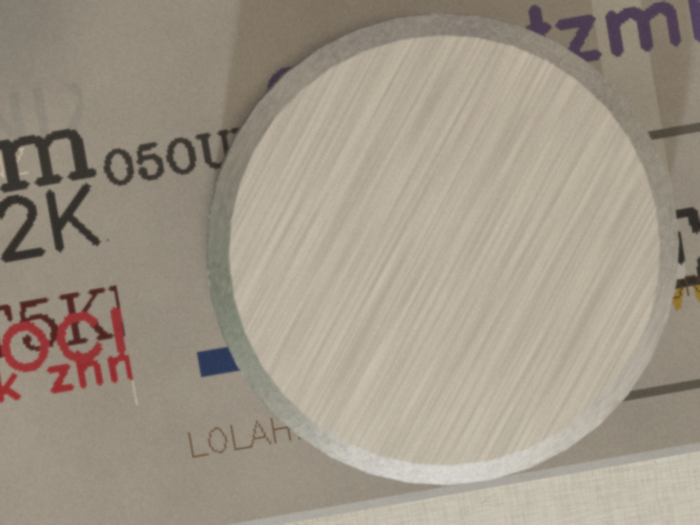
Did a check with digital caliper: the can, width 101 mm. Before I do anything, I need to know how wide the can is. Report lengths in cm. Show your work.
Real size ~ 10.1 cm, as given
There's nothing to calculate: the width is 10.1 cm.
